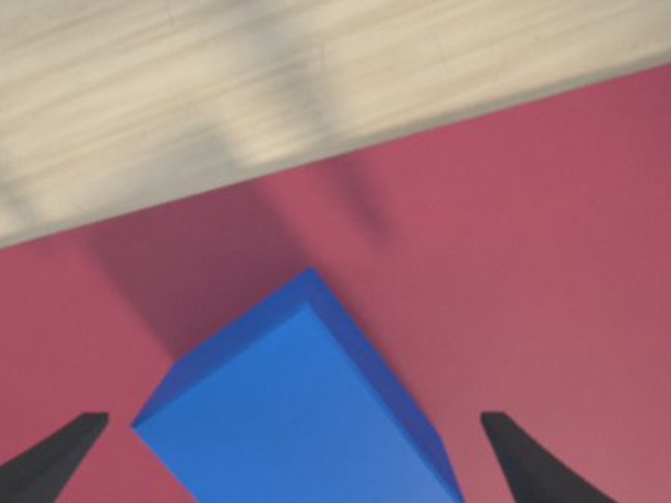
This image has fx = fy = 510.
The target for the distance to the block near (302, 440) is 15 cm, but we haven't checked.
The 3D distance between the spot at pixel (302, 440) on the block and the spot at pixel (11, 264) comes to 11 cm.
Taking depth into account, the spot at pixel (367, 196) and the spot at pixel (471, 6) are 6 cm apart.
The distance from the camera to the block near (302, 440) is 13 cm.
